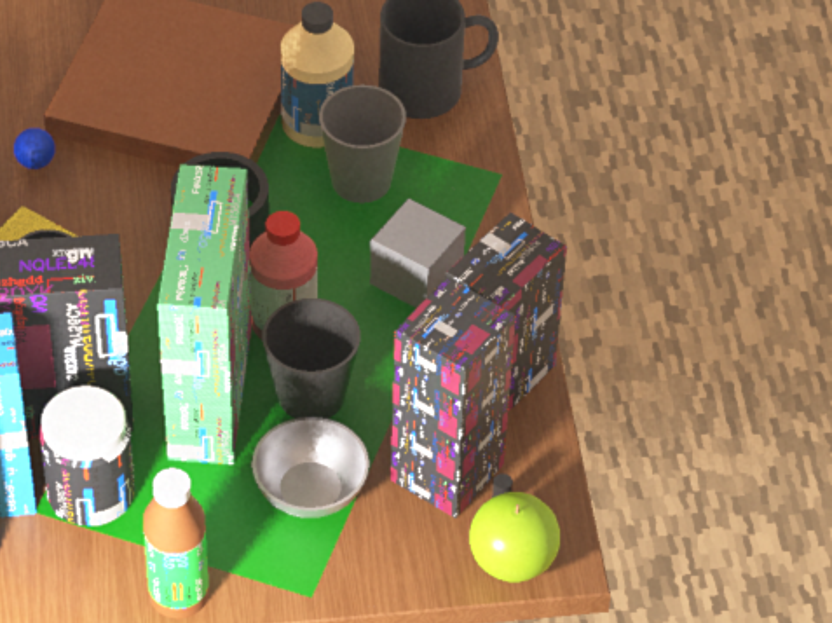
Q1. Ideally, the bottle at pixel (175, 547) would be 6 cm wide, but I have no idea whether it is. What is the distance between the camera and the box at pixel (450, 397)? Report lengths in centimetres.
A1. 253 cm

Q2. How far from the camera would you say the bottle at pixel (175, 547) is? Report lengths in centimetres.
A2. 251 cm

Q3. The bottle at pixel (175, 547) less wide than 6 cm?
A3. yes

